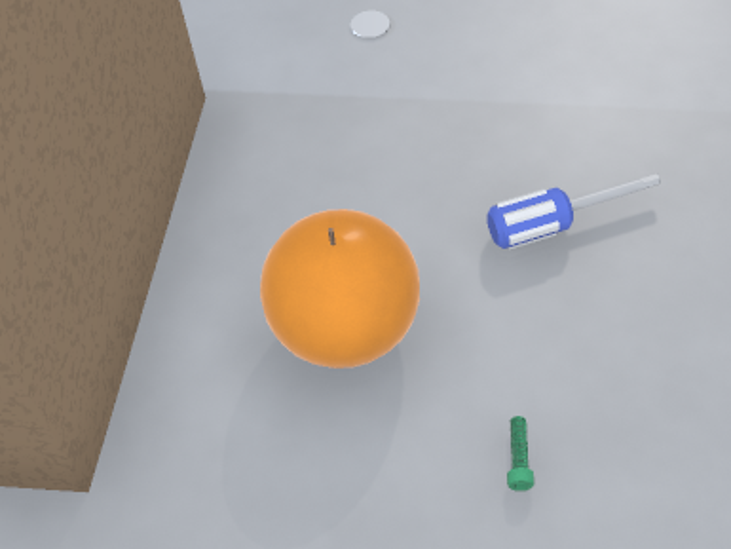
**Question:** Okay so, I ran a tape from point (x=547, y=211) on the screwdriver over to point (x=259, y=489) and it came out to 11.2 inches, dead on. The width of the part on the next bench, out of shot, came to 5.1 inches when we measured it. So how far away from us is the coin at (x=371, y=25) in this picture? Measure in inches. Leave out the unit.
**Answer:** 39.9

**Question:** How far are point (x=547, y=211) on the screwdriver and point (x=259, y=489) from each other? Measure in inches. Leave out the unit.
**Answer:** 11.2

